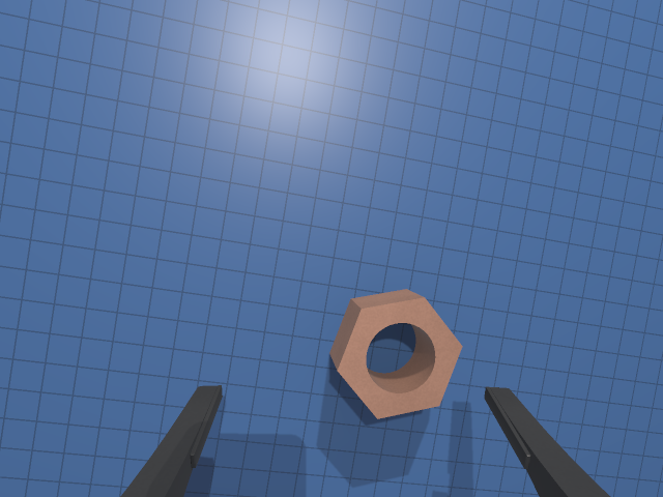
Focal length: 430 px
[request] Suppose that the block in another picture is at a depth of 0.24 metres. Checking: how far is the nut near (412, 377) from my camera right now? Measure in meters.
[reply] The nut near (412, 377) sits about 0.155 metres away.
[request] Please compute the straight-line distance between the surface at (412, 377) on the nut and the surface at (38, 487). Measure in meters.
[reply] Looks like 0.138 metres.
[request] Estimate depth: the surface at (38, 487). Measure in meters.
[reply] Roughly 0.151 metres.
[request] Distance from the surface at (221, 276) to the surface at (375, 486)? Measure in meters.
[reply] roughly 0.102 metres
